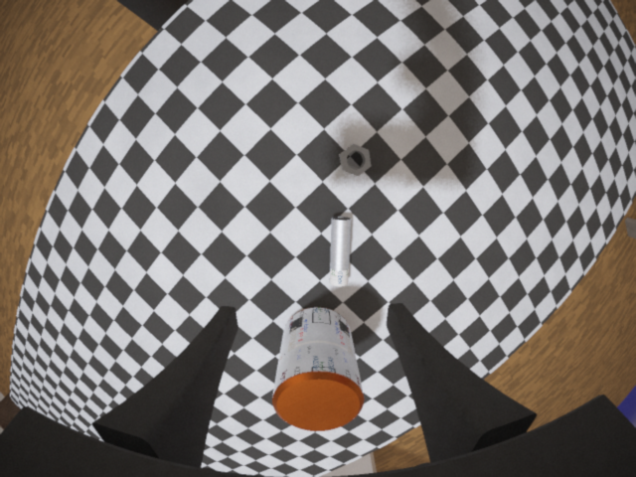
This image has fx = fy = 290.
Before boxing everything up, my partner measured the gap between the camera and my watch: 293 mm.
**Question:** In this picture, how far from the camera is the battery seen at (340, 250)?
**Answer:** About 261 mm

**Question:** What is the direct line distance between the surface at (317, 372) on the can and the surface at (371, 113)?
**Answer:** About 227 mm

